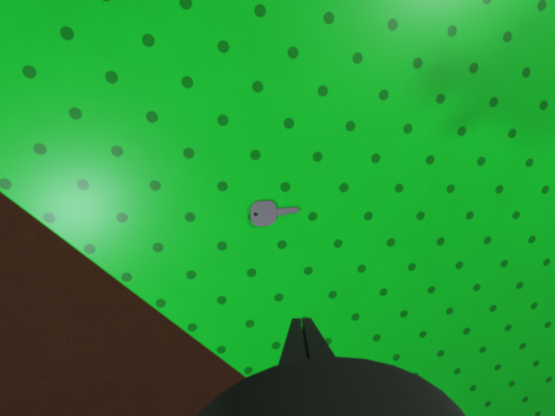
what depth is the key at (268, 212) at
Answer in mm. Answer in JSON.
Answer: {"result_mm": 314}
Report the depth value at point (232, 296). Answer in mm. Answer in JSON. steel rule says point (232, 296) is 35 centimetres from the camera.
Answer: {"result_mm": 350}
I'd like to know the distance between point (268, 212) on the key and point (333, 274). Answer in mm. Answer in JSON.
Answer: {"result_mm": 101}
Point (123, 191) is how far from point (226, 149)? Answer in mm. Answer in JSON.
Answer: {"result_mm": 97}
